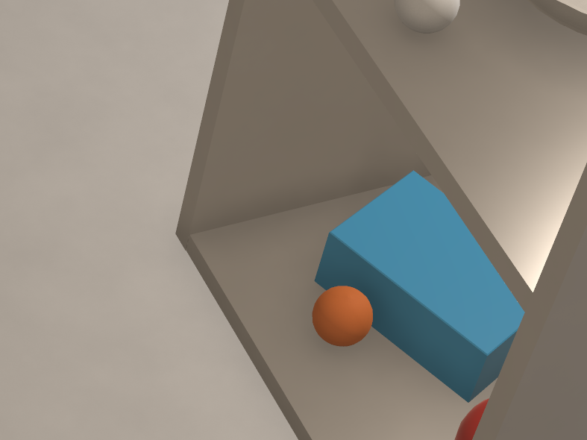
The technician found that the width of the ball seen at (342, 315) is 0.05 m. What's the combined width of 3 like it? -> 0.15 m
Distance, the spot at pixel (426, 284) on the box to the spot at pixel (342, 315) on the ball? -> 0.08 m
